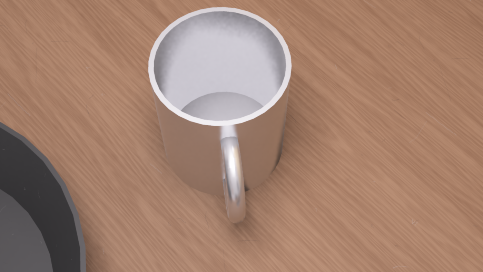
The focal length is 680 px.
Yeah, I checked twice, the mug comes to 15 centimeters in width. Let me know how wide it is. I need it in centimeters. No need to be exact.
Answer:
15 centimeters
